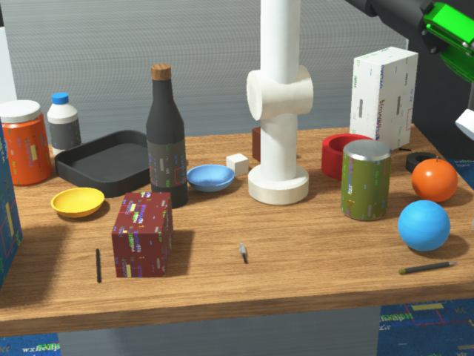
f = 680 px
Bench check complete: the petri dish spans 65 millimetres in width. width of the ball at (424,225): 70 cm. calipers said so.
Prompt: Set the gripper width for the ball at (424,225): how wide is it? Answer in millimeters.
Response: Roughly 70 millimetres. The 70 cm figure must have the wrong number or unit.

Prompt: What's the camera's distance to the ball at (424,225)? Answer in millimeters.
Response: 943 millimetres

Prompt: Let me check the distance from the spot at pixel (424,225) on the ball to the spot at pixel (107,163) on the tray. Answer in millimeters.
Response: 599 millimetres

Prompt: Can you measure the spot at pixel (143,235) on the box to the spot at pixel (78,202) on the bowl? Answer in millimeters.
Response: 263 millimetres

